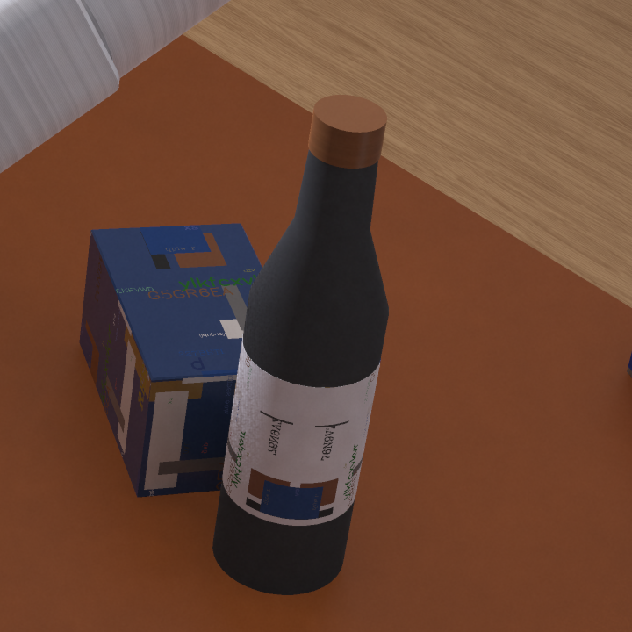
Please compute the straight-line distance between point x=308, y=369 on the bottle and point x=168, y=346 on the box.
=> ~11.6 cm
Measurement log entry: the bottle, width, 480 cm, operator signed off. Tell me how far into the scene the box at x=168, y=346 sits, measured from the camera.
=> ~112.9 cm
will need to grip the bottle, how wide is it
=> I think there's been a mix-up: it looks like 5.9 cm, not 480 cm.
